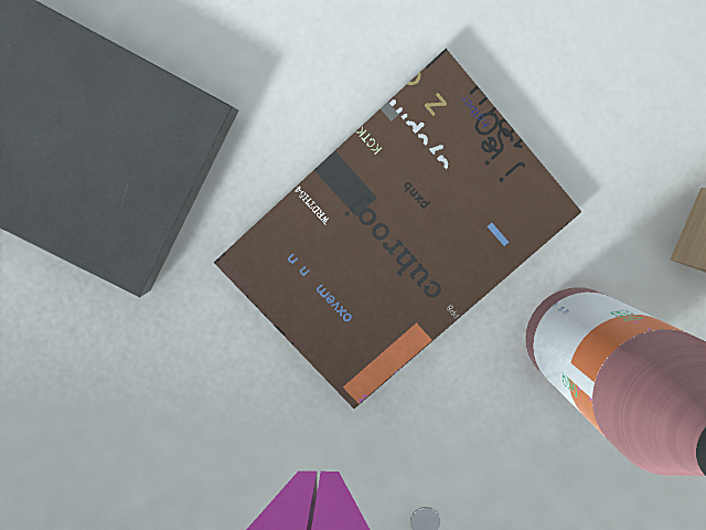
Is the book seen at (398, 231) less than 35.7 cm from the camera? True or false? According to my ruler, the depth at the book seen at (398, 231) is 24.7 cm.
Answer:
True
